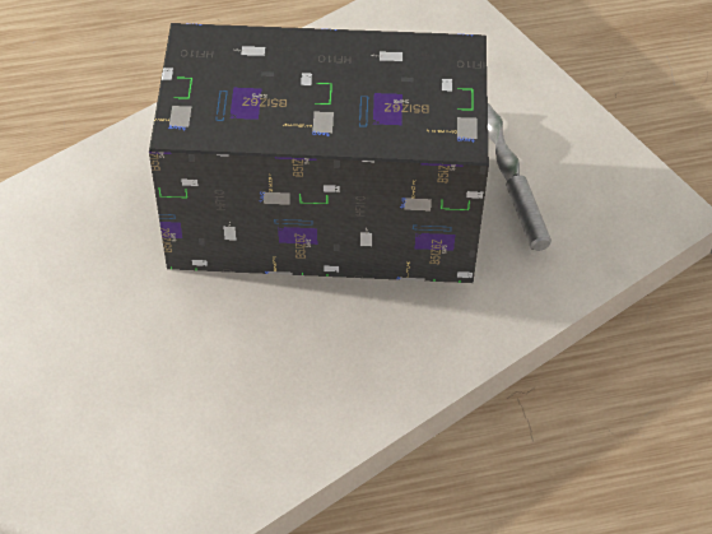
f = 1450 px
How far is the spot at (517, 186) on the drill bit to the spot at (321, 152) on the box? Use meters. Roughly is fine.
0.11 meters
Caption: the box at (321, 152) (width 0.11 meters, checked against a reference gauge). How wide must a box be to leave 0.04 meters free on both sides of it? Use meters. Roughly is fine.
0.19 meters
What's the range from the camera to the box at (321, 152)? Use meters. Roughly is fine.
0.47 meters
